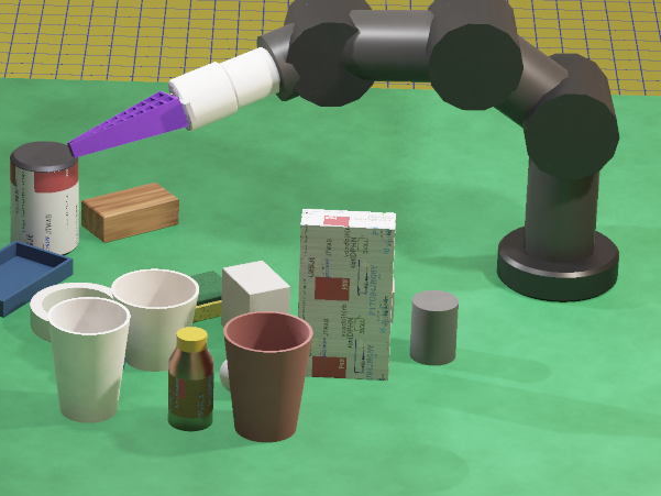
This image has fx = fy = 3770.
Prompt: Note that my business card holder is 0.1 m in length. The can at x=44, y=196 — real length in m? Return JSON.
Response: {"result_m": 0.12}

